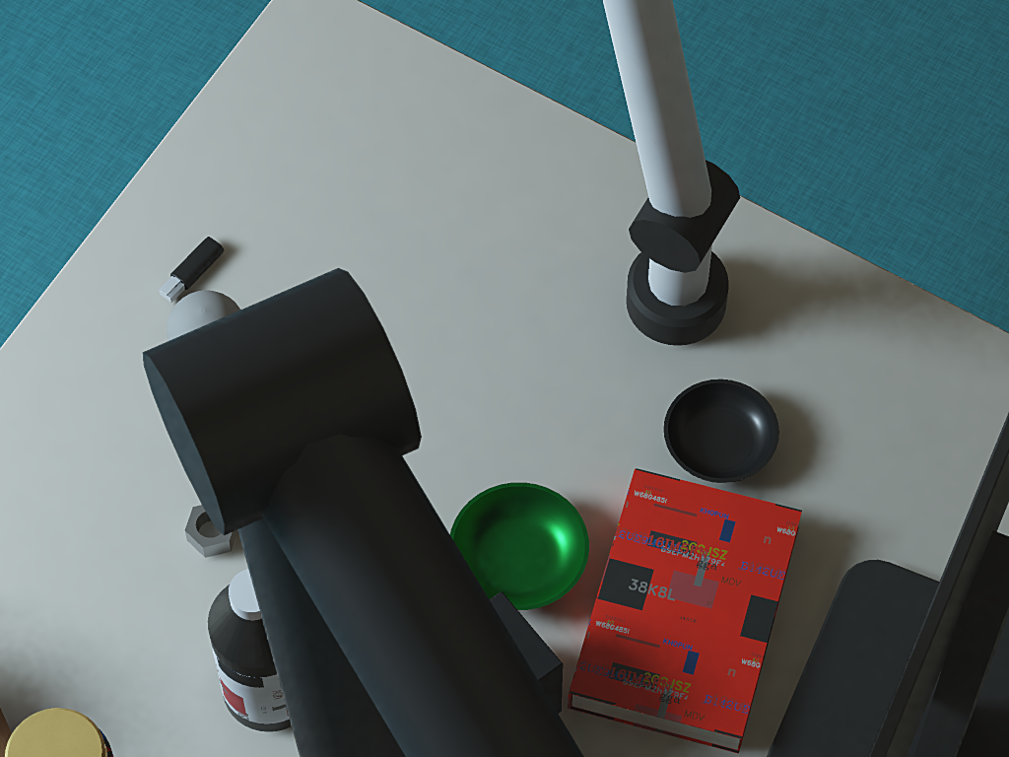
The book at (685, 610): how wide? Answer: 0.12 meters
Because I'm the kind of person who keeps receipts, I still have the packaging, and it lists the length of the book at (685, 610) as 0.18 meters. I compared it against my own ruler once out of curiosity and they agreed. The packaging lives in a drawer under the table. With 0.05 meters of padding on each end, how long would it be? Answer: 0.28 meters
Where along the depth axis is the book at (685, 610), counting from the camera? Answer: 2.13 meters
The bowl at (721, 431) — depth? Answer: 2.22 meters
